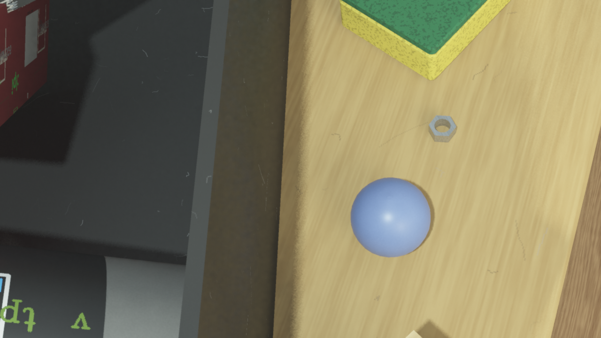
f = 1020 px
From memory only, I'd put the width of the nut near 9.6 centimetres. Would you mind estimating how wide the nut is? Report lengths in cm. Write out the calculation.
Distance ≈ 54.5 cm
Edge pixels: (428, 128), (456, 129)
Span in pixels = √((456 - 428)² + (129 - 128)²) = 28 px
Physical span = distance · span in pixels / focal length = 54.5 · 28 / 1020 = 1.5 cm
